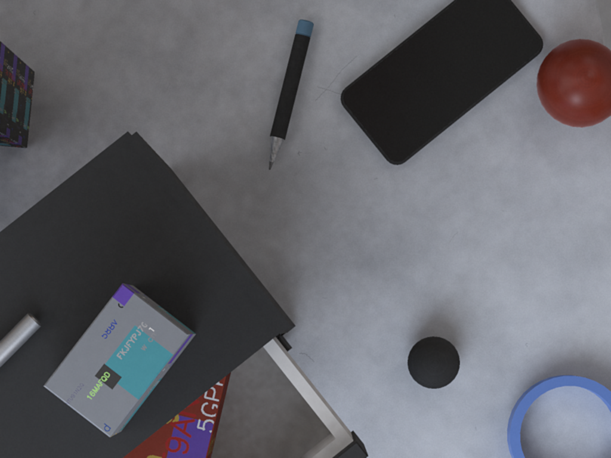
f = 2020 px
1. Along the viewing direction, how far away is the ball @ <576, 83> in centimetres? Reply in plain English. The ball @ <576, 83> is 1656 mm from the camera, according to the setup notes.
165.6 centimetres, going by the figure you gave.
